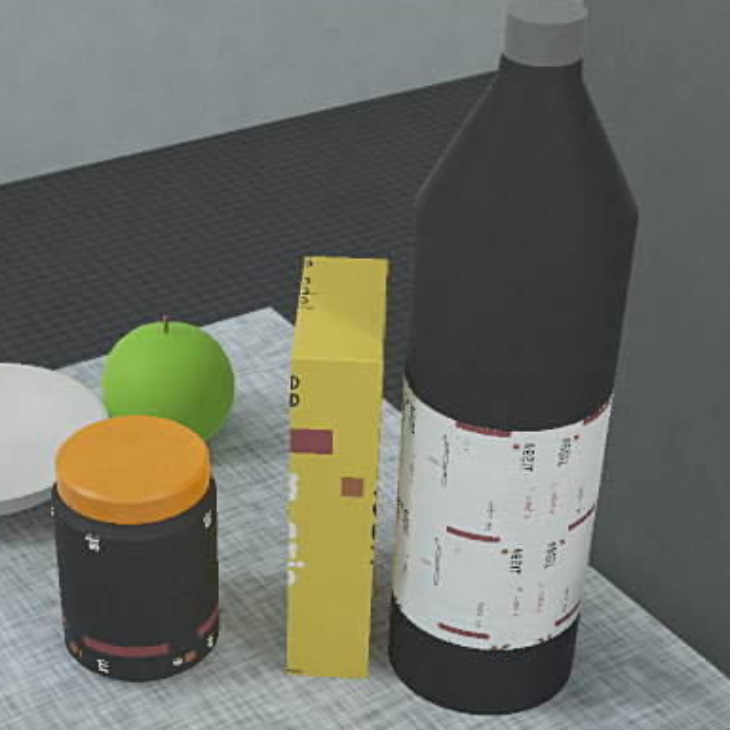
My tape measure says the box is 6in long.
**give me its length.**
6in.

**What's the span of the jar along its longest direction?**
About 3.8in.

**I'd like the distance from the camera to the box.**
About 22.2in.

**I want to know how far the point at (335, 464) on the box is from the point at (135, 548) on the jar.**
About 2.9in.

